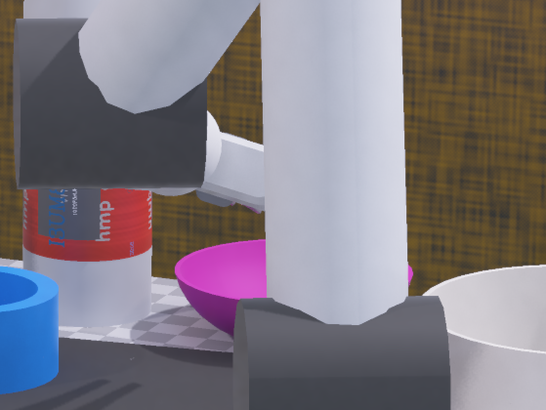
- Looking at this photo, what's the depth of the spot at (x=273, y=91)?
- ~219 cm.
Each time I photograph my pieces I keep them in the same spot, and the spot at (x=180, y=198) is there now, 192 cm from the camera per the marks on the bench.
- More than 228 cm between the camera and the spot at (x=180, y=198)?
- No.
